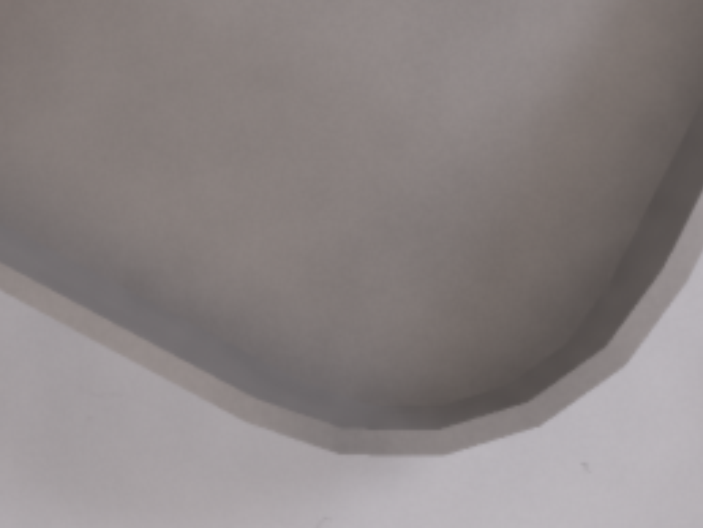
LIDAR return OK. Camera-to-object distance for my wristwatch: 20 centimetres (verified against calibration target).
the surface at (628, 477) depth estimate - 20.1 centimetres
